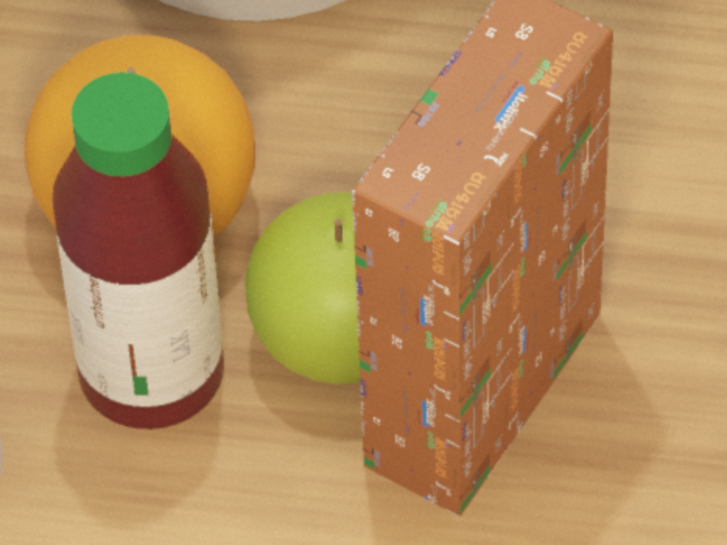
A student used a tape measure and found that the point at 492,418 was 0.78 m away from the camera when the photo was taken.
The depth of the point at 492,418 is 0.78 m.
